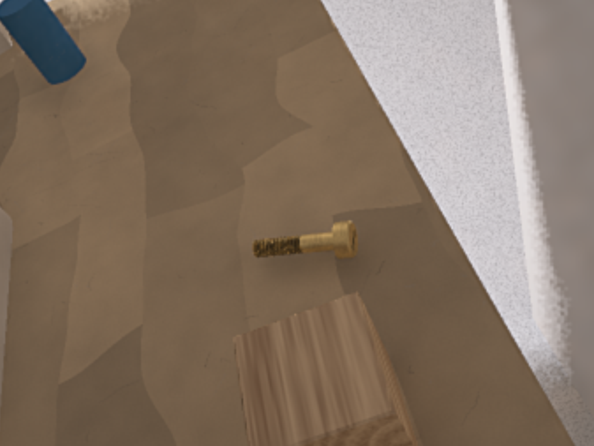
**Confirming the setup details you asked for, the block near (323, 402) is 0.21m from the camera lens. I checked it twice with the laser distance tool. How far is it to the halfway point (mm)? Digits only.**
105

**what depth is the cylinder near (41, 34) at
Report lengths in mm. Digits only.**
498

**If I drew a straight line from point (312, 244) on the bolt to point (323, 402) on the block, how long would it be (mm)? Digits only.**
110

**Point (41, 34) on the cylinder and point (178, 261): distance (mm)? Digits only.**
254

